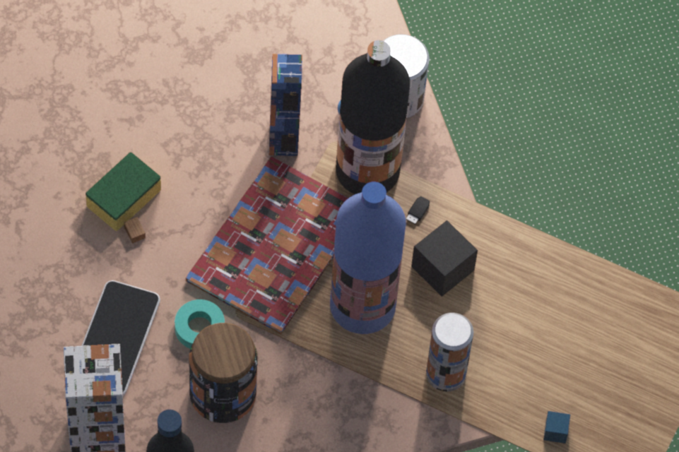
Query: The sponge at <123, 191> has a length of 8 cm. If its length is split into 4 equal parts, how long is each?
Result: 2 cm
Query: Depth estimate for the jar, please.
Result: 332 cm
